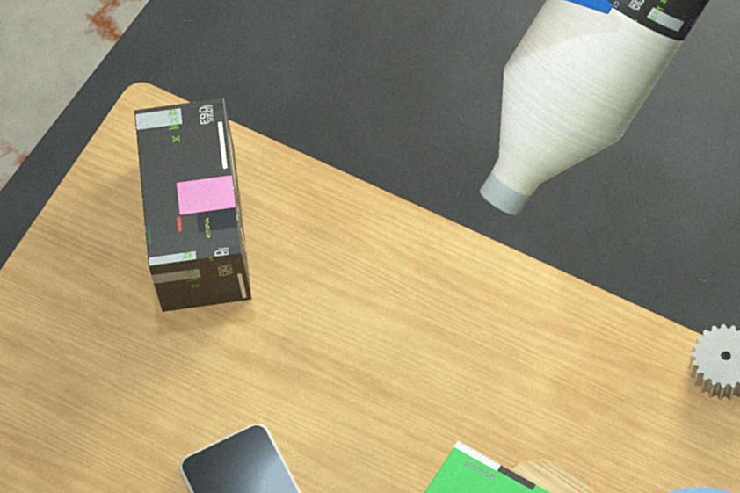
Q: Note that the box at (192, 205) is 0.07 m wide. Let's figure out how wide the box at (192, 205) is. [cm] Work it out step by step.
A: Real size ≈ 7.0 cm (as stated)
No estimate is needed, so the answer is 7.0 cm.
